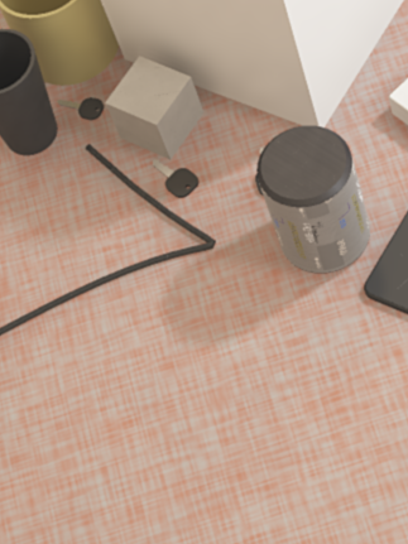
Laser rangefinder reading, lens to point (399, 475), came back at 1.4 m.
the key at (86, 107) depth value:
1.63 m
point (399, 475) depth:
1.4 m
